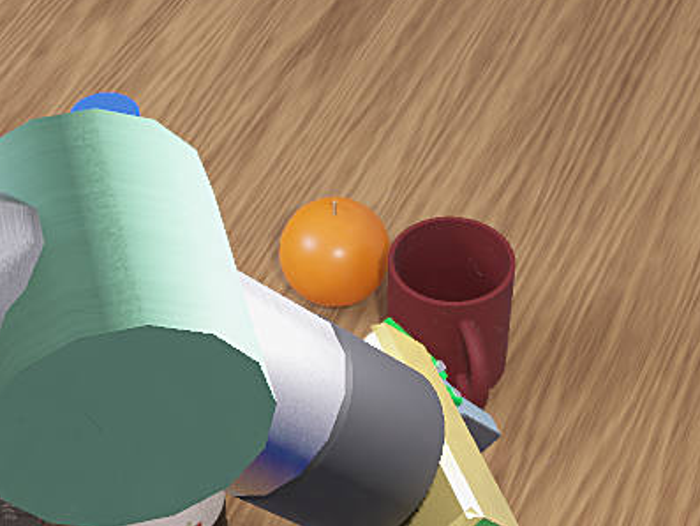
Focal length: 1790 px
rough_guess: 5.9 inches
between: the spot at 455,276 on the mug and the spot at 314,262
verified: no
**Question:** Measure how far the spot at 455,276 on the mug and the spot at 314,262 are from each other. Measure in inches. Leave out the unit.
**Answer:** 3.3

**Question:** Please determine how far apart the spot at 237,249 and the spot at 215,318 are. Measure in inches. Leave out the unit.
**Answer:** 26.7

